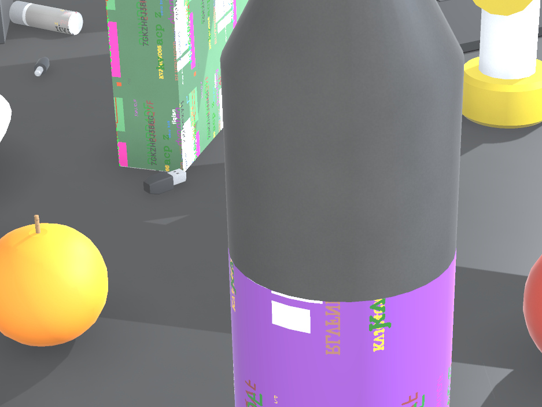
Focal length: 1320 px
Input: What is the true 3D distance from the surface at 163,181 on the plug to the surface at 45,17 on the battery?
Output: Roughly 14.1 inches in a straight line.
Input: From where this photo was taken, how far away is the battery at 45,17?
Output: Roughly 47.3 inches.
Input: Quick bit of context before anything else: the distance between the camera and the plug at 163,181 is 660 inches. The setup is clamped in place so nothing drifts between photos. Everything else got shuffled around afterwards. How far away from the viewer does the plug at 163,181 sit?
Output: That 660 inches doesn't fit this picture. I'd estimate 35.6 inches.
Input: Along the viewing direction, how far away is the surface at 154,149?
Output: About 36.7 inches.
